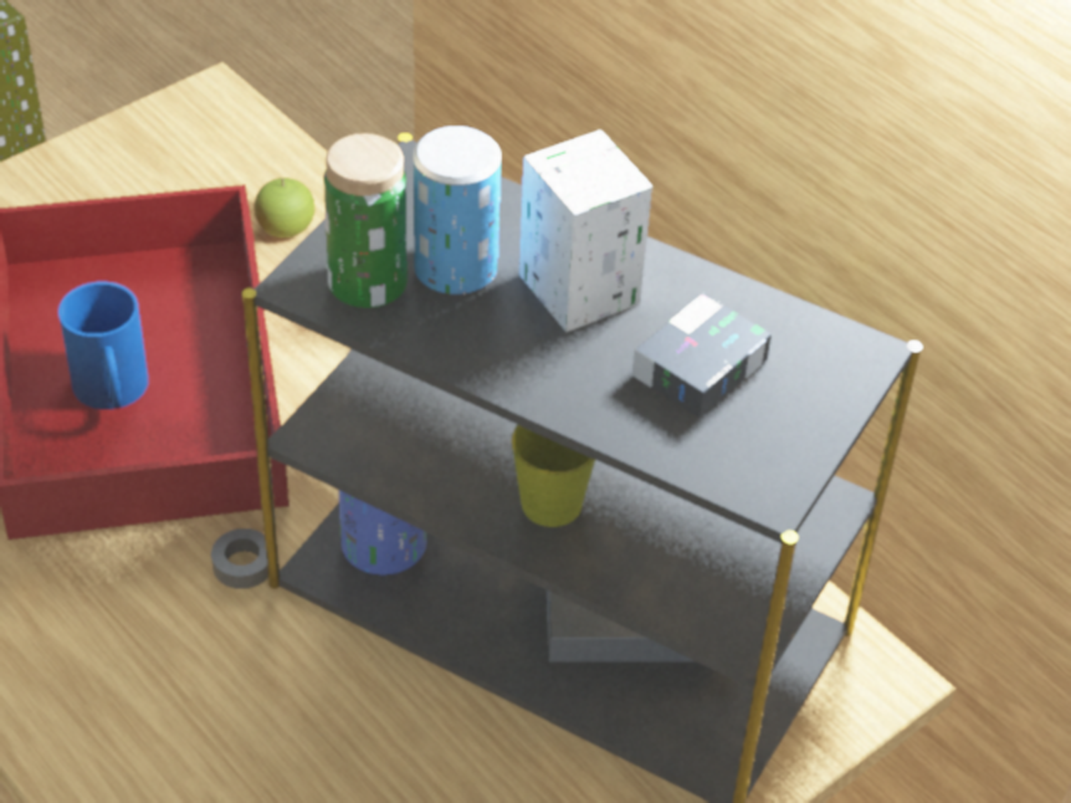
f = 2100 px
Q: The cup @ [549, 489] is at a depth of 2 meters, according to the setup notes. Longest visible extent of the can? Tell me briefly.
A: 0.16 meters.
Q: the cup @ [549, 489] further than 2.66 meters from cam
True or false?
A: false
